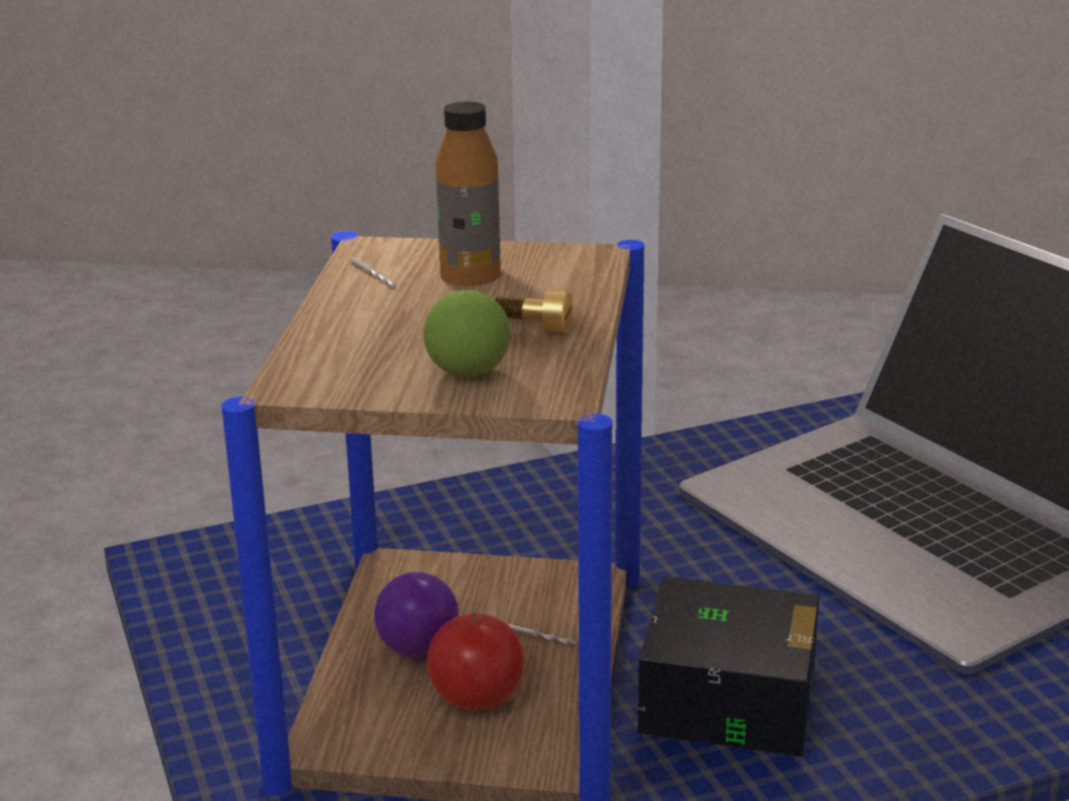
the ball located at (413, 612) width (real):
65 mm
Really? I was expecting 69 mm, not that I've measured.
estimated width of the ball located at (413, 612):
65 mm
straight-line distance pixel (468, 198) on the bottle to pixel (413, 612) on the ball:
319 mm
